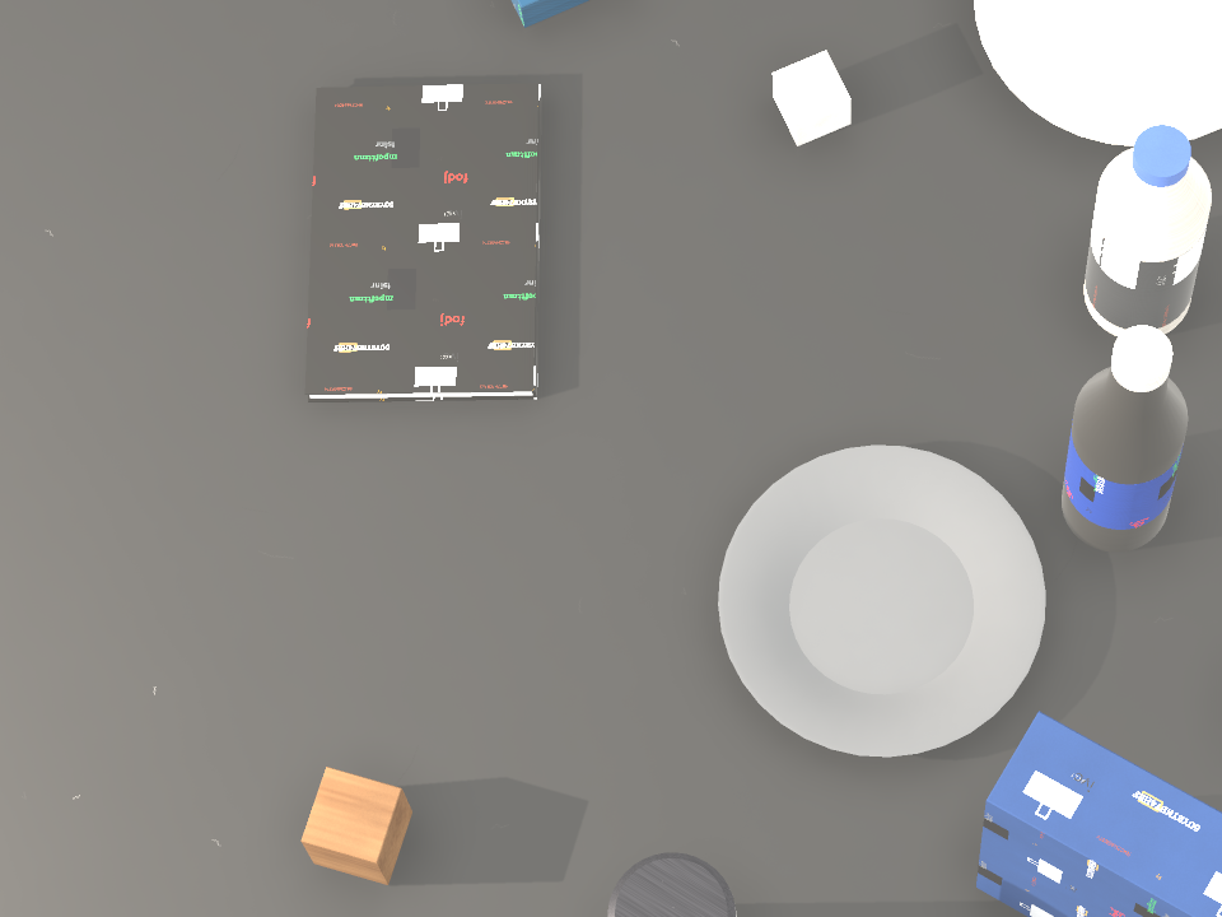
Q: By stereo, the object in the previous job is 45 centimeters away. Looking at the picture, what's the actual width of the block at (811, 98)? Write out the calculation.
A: Depth ≈ 220.5 cm
Opposite edges: (780, 111), (843, 85)
Size in pixels = √((843 - 780)² + (111 - 85)²) = 68 px
Focal length ≈ 3810 px
Real size = depth × size in pixels / focal length = 220.5 × 68 / 3810 = 3.9 cm
